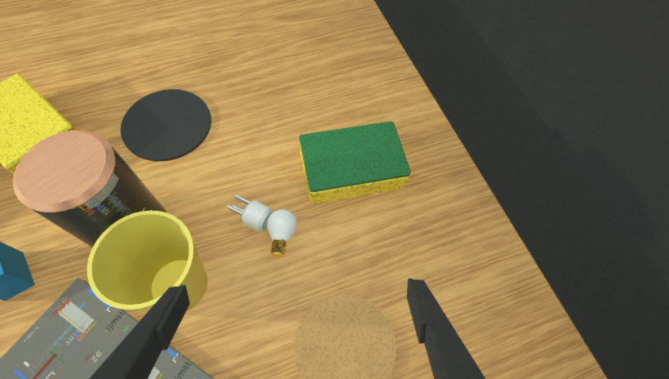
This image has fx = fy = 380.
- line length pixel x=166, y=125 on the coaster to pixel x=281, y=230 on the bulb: 19.1 centimetres
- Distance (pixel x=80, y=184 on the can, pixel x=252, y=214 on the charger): 14 centimetres
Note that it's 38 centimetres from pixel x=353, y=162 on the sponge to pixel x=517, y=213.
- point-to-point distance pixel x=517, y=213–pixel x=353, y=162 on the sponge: 38 centimetres
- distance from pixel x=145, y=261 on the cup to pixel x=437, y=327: 29.2 centimetres
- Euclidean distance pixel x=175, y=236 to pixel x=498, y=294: 29.4 centimetres
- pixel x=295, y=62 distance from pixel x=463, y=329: 36 centimetres
